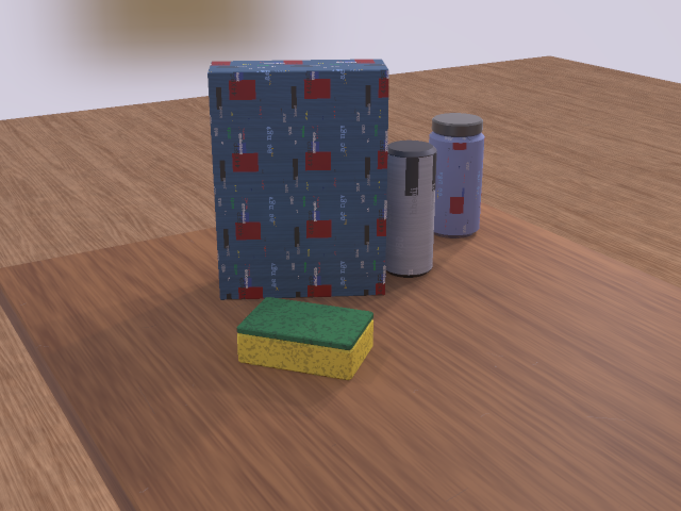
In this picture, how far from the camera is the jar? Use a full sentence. The z-distance from the camera to the jar is 101.8 centimetres.
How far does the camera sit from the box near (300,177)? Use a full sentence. Along the camera's viewing axis, the box near (300,177) is 85.5 centimetres out.
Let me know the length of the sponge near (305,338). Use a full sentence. The overall length of the sponge near (305,338) works out to 11.6 centimetres.
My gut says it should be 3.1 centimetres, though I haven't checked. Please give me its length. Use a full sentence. Along its longest axis, the sponge near (305,338) measures 11.6 centimetres.
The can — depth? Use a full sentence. The z-distance from the camera to the can is 91.4 centimetres.
